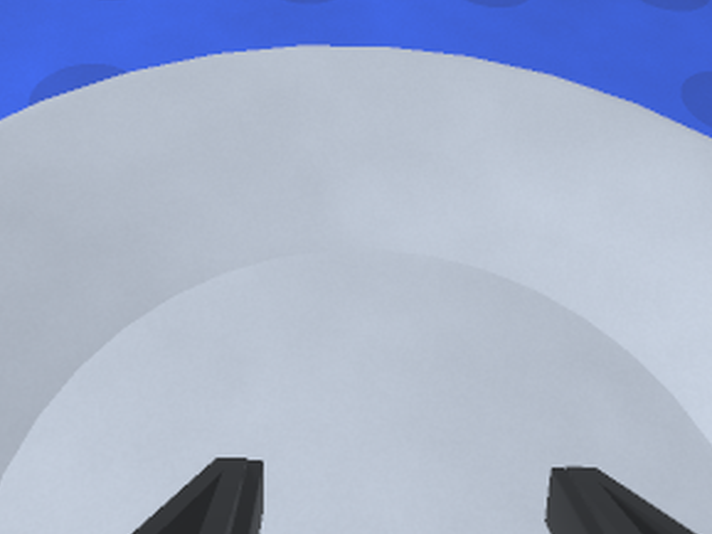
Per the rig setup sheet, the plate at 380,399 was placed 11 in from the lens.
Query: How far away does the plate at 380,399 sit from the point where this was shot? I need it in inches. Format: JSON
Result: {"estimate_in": 11}
